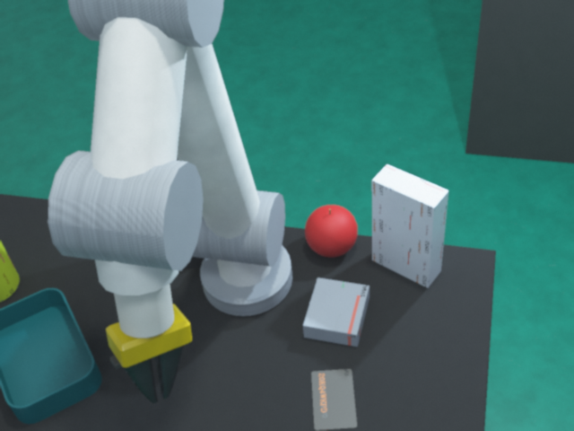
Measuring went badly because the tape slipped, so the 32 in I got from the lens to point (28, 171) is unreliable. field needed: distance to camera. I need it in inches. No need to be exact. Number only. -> 93
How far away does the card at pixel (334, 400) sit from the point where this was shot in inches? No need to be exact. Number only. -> 39
